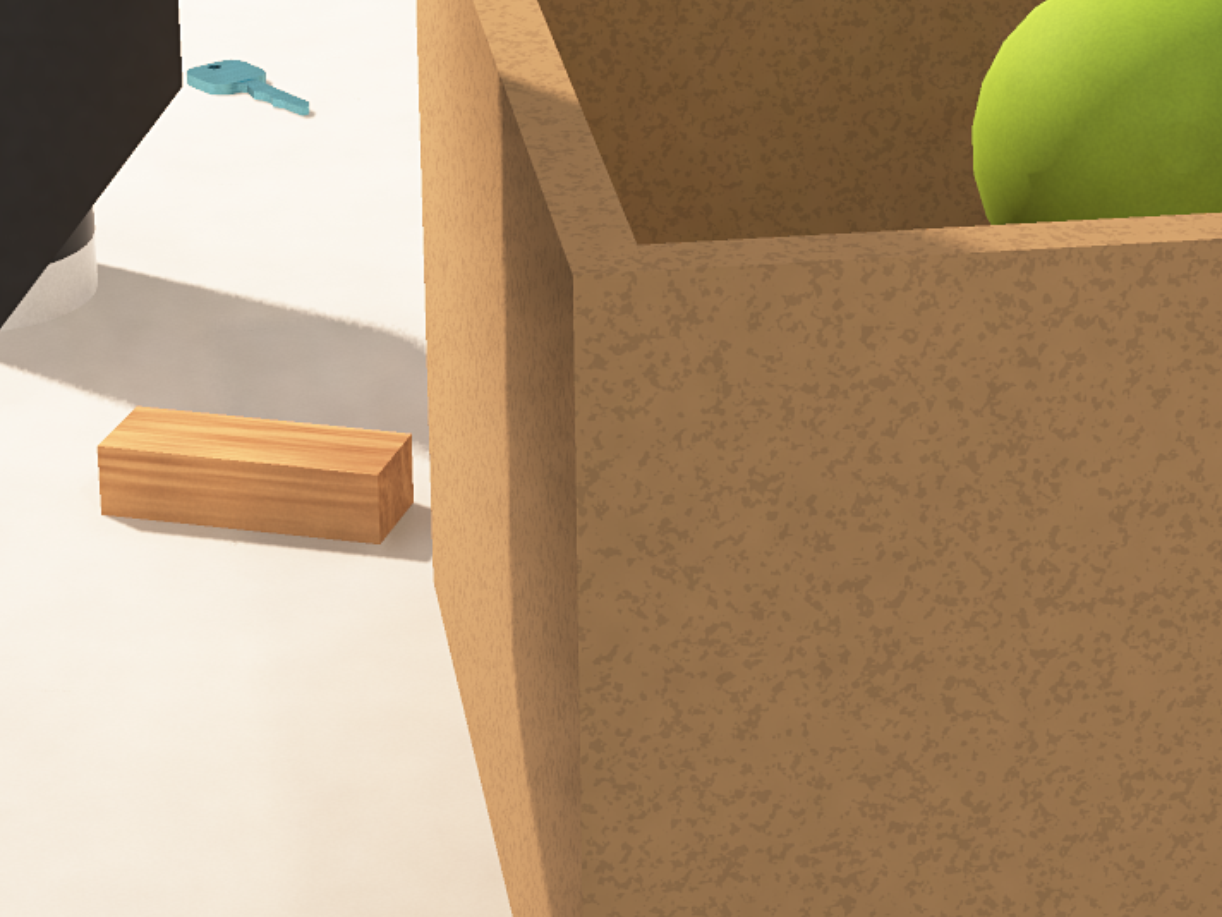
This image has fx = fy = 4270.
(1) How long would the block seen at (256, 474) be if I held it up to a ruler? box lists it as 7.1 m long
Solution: It looks closer to 7.1 cm, so I'd double-check that 7.1 m.
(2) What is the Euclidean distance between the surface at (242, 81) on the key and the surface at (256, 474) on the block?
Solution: I'd say 31.6 cm.
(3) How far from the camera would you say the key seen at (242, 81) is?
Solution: Maybe 125.3 cm.
